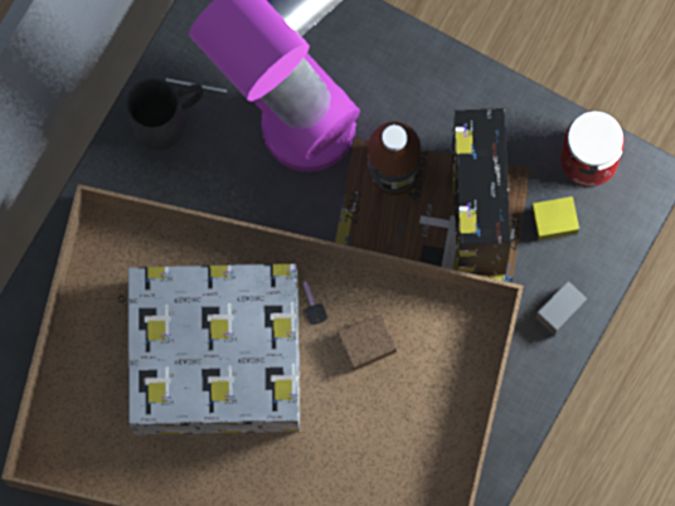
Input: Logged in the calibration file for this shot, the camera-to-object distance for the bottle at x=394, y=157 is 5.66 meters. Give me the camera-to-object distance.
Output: Depth: 5.66 meters.
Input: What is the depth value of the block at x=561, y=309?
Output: That's 5.76 meters.
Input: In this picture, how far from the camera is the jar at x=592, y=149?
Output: The camera is 5.7 meters from the jar at x=592, y=149.
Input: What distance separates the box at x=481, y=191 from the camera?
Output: The camera is 5.57 meters from the box at x=481, y=191.
